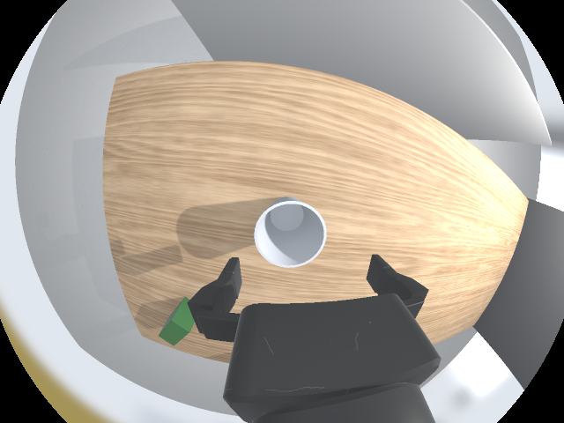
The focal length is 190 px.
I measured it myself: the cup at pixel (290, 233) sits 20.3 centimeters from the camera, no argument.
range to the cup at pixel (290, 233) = 20.3 centimeters
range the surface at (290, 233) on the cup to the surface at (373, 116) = 16.4 centimeters
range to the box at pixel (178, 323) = 18.9 centimeters
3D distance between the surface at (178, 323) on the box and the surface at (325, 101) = 32.1 centimeters
